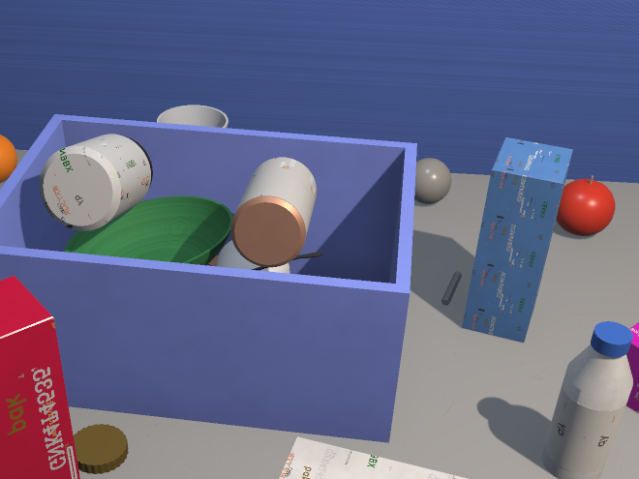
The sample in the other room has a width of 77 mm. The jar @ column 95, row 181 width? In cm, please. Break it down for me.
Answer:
Distance ≈ 84.7 cm
Edges: (82, 141), (110, 220)
Size in the image = √((110 − 82)² + (220 − 141)²) = 84 px
Focal length ≈ 940 px
Real size = distance × size in the image / focal length = 84.7 × 84 / 940 = 7.6 cm
